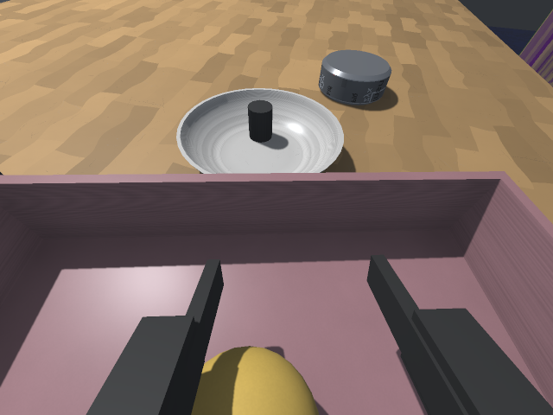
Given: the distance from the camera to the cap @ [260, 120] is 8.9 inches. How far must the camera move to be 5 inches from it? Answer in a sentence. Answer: That comes to 3.9 inches.
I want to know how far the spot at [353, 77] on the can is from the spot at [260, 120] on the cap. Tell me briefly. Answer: Straight line: 5.3 inches.
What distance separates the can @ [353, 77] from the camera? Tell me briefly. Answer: 11 inches from the camera.
